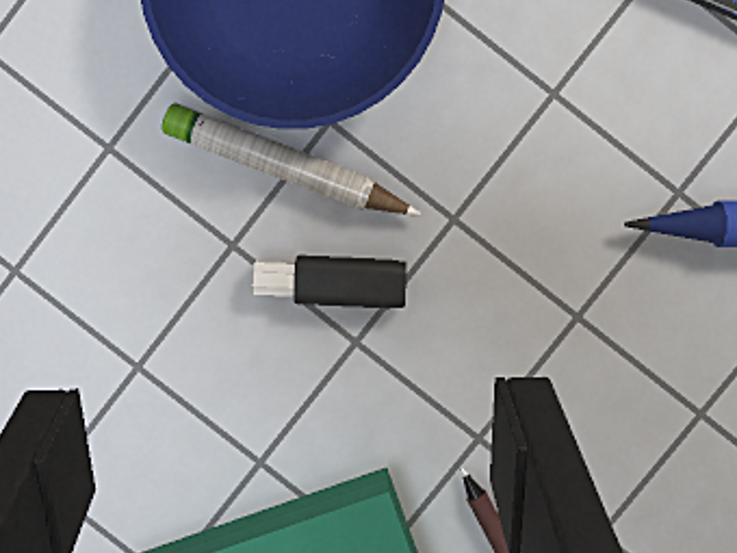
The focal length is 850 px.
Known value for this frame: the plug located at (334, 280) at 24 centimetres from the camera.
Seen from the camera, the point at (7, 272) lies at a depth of 25 centimetres.
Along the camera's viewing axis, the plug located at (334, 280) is 24 centimetres out.
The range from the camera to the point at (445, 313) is 25 centimetres.
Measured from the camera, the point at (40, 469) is 10 centimetres away.
